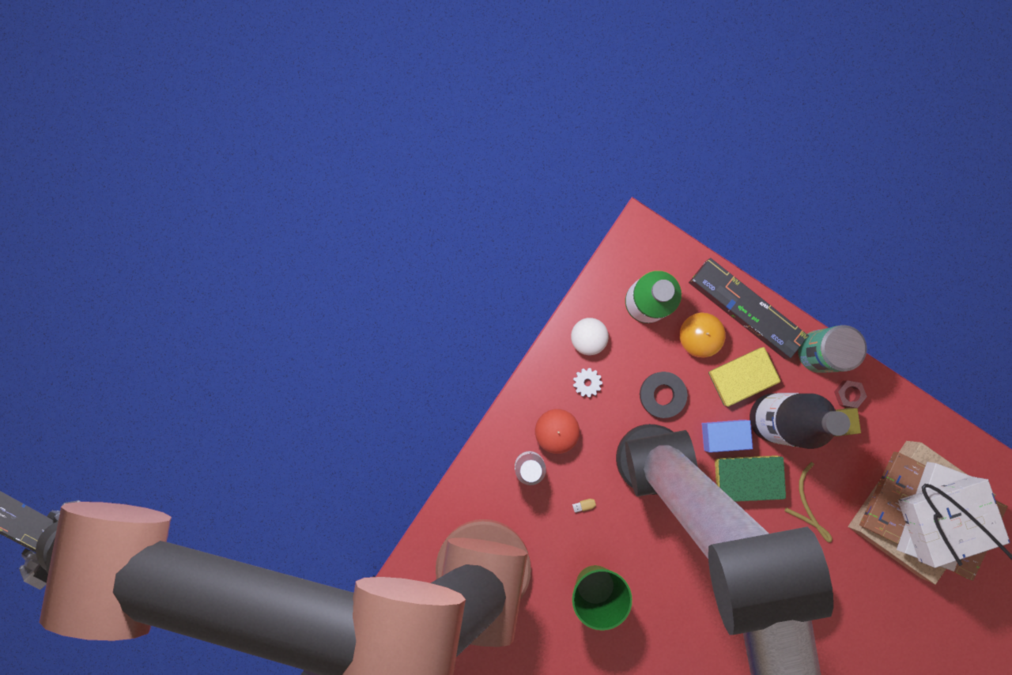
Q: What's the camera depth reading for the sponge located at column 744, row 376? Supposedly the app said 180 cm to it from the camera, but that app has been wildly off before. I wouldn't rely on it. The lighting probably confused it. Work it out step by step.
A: True size ~ 6.0 cm
Edges: (735, 358), (752, 394)
Size in pixels = sqrt((752 - 735)**2 + (394 - 358)**2) = 40 px
Focal length ~ 1000 px
Depth = focal length * true size / size in pixels = 1000 * 6.0 / 40 = 150.0 cm
